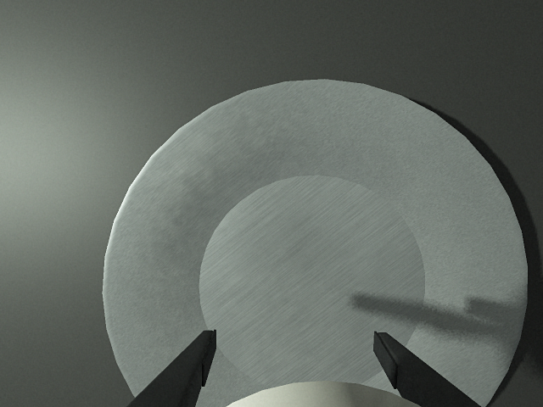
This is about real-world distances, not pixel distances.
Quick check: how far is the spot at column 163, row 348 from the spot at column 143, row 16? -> About 200 millimeters
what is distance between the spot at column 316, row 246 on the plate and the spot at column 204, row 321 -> About 86 millimeters
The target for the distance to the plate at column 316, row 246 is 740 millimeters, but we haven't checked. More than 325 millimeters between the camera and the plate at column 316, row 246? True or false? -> False
